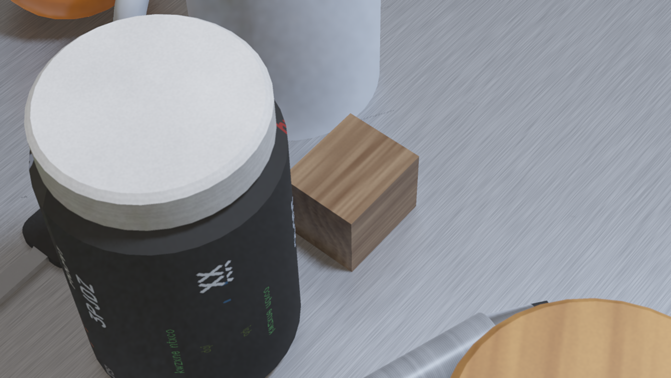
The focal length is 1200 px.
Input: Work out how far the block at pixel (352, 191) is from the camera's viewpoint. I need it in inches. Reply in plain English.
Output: Approximately 15.5 inches.
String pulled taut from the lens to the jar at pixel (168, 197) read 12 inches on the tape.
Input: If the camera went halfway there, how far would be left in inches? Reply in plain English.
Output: It works out to 6 inches.
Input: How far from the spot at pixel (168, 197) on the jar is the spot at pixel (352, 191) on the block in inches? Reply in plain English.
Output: Straight line: 4.6 inches.
